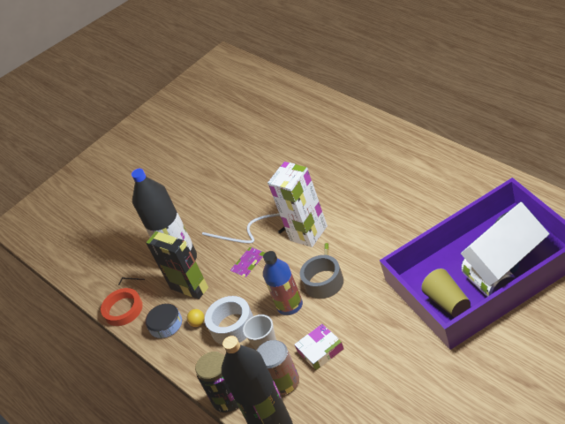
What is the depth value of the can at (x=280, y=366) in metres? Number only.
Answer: 2.21
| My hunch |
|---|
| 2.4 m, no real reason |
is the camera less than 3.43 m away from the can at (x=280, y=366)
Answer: Yes
